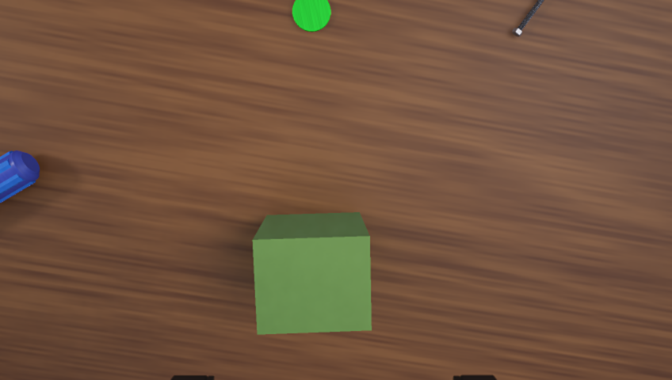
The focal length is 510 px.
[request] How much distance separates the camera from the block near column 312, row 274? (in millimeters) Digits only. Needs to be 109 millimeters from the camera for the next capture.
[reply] 229
